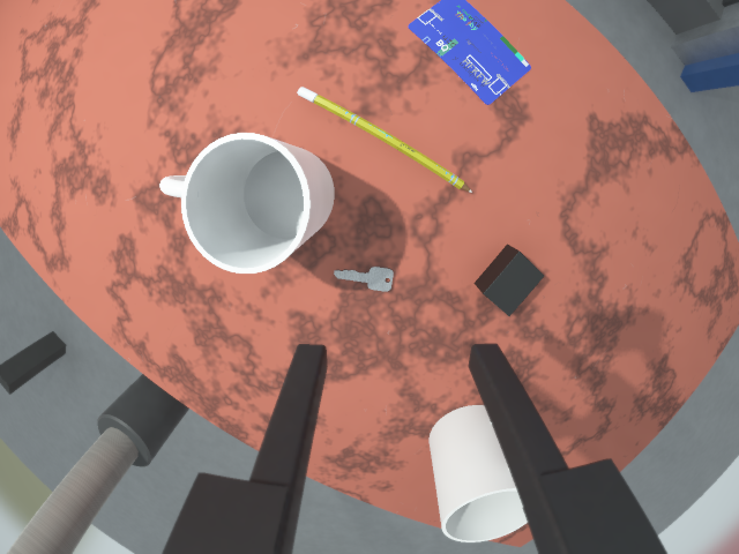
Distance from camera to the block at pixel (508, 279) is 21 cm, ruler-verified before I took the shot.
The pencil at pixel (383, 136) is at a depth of 20 cm.
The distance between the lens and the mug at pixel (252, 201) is 22 cm.
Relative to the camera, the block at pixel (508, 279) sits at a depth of 21 cm.
